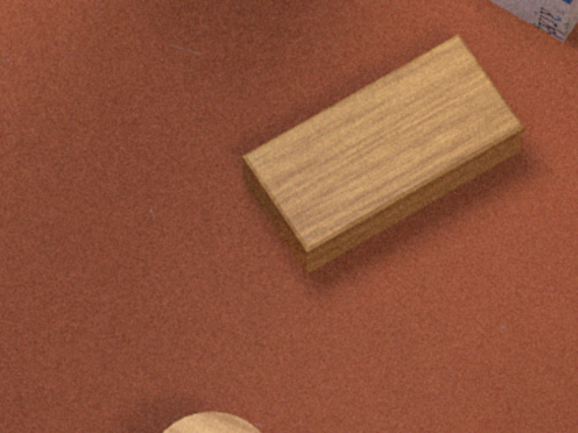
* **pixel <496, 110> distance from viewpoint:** 1.82 m
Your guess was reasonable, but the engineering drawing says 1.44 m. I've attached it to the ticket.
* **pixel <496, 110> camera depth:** 1.44 m
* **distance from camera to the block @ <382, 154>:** 1.43 m
